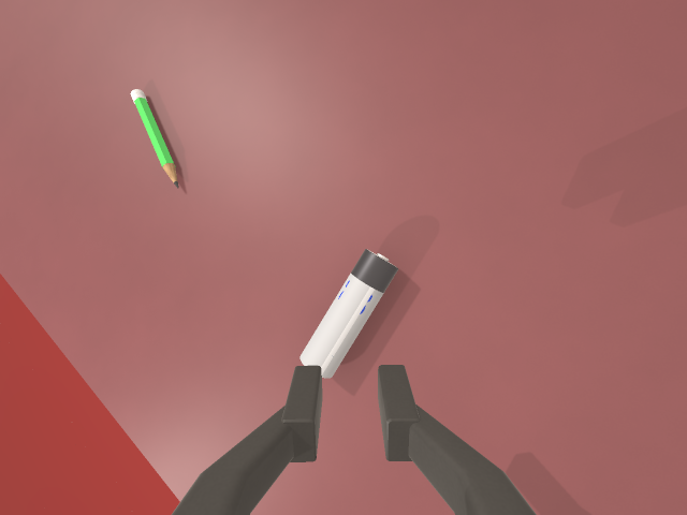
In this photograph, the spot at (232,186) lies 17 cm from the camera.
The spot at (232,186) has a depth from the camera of 17 cm.
